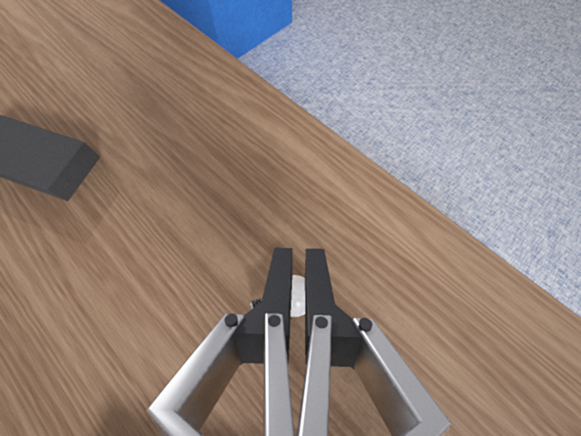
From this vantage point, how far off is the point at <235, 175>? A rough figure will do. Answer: 21 centimetres
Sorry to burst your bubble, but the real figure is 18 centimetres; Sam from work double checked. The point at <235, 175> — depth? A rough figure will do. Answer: 18 centimetres
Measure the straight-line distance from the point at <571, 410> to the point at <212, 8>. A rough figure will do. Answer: 121 centimetres
